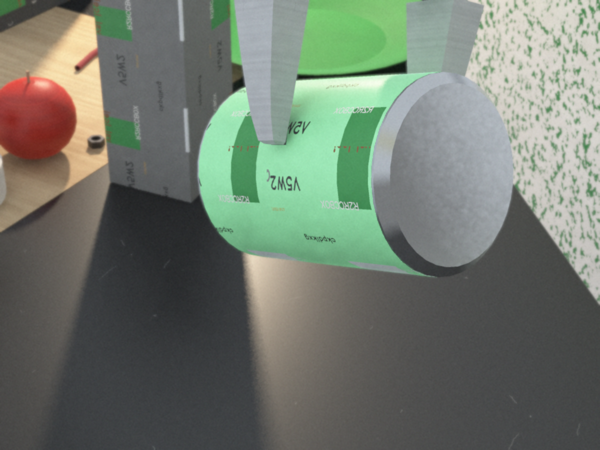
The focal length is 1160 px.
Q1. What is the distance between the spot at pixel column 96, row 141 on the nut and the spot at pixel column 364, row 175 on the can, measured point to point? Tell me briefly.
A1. Around 0.615 m.

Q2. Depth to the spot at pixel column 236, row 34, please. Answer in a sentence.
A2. That's 1.173 m.

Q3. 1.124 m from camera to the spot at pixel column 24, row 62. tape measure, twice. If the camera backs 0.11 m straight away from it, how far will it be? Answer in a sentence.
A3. That comes to 1.234 m.

